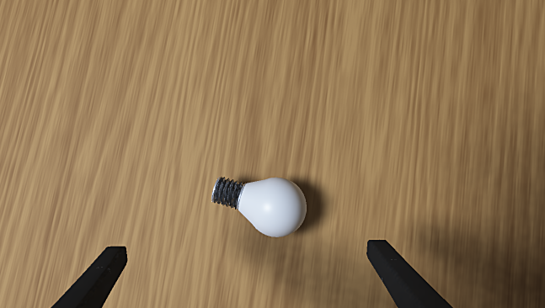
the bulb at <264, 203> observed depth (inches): 6
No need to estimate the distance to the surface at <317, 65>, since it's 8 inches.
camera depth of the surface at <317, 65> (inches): 8
